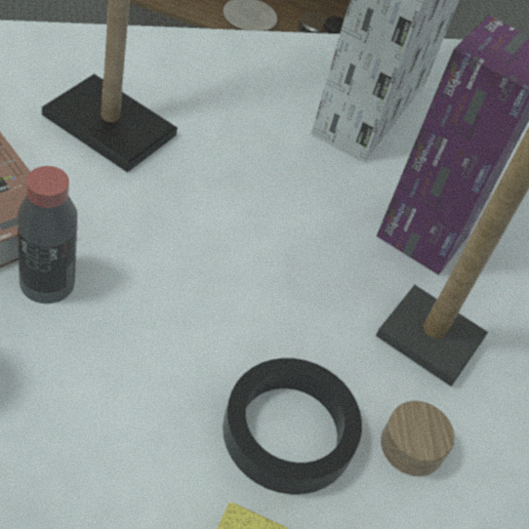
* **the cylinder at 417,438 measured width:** 5.1 cm
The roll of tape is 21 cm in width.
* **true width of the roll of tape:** 21 cm
